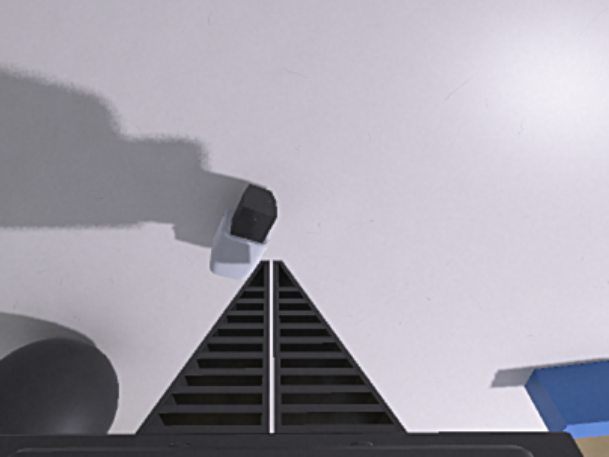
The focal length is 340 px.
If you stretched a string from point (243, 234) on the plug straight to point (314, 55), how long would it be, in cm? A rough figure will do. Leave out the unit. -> 6
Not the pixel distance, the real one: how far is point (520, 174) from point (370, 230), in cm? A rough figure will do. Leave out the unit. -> 6
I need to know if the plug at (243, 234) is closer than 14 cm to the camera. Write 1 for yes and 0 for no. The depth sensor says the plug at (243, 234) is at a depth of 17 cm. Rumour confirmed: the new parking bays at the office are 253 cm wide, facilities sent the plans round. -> 0.
